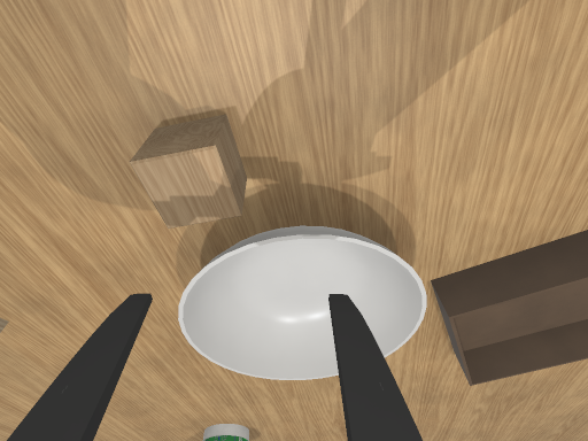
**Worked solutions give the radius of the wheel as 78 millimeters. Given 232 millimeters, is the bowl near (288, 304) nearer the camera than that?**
no

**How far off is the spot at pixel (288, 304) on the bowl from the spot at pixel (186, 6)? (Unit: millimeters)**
225 millimeters

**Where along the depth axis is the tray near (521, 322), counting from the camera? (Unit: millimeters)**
315 millimeters

